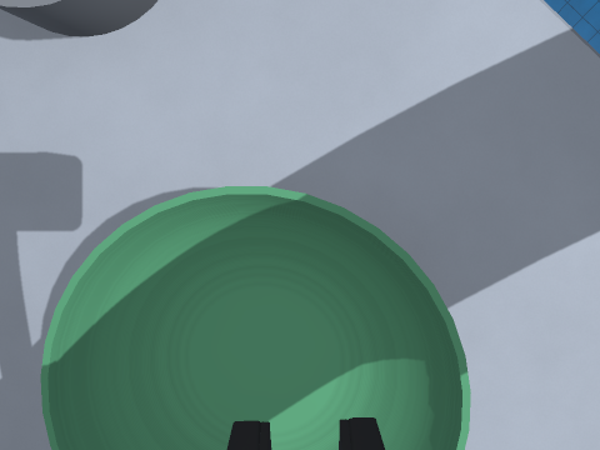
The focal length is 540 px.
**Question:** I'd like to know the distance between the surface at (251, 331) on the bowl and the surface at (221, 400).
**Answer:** 3.7 centimeters

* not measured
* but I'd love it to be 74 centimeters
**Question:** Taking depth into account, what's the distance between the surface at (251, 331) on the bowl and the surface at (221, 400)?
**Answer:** 3.7 centimeters

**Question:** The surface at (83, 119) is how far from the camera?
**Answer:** 25.2 centimeters

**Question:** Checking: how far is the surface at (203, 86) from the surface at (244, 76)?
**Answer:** 1.9 centimeters

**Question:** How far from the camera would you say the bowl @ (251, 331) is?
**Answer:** 25.4 centimeters

